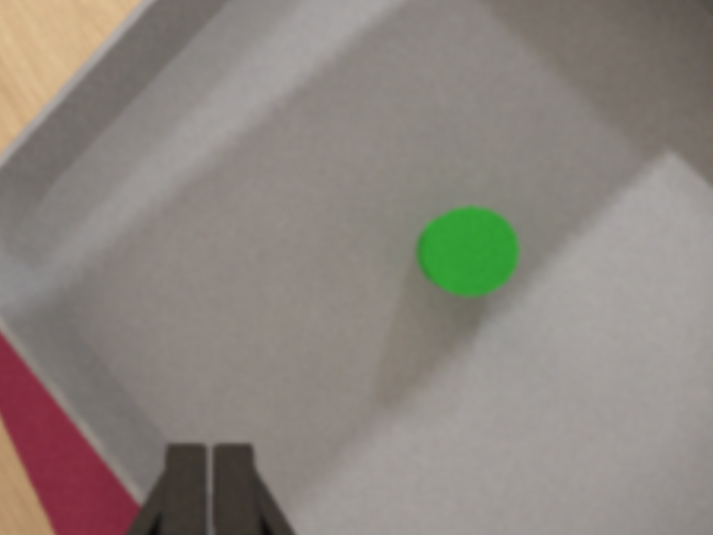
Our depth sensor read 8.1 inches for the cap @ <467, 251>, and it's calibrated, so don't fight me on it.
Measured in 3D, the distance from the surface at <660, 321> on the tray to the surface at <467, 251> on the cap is 2.9 inches.
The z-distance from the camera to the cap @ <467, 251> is 8.1 inches.
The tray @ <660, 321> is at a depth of 9.4 inches.
